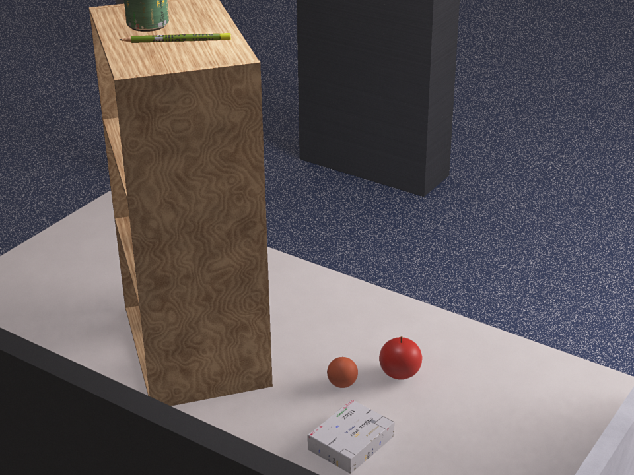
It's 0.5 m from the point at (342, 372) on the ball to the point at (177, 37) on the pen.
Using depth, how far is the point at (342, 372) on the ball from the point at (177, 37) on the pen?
0.5 m

